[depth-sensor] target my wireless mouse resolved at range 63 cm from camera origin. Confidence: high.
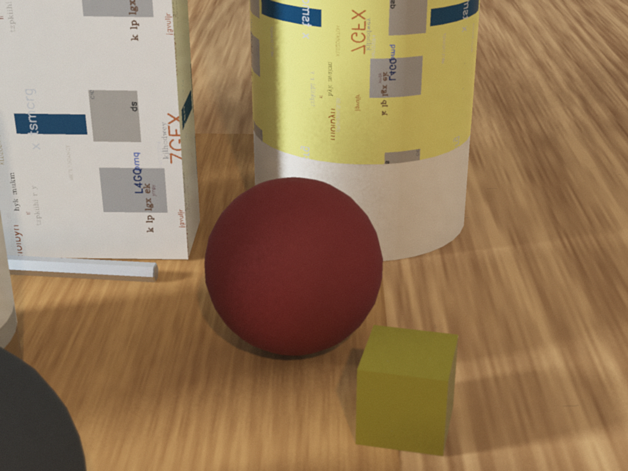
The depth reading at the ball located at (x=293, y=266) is 30 cm.
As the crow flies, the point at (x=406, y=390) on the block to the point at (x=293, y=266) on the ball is 5 cm.
